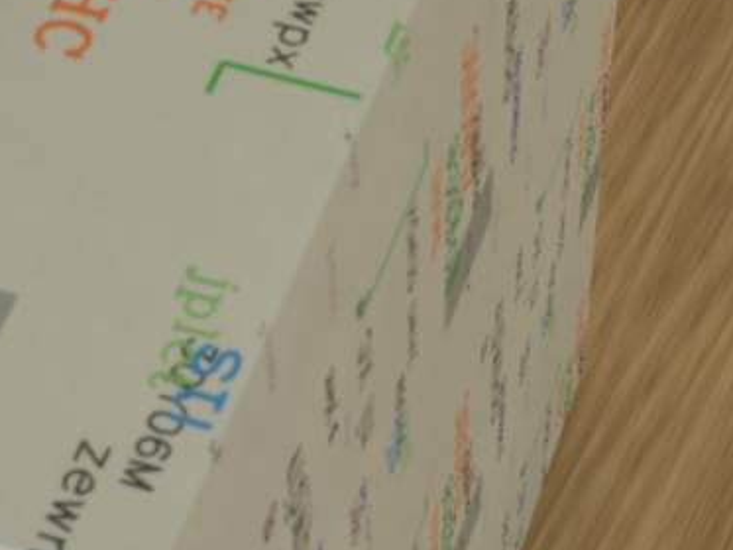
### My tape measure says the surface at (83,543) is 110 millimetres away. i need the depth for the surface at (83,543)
110 millimetres

